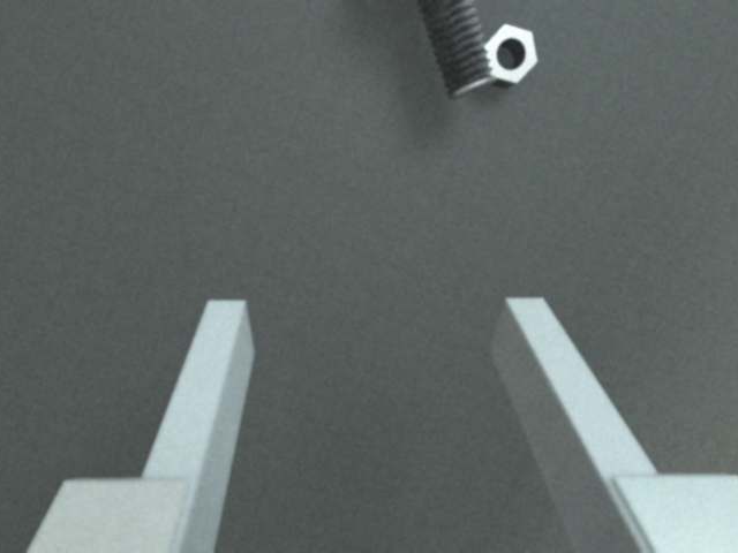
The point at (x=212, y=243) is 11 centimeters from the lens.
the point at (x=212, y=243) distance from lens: 11 centimeters
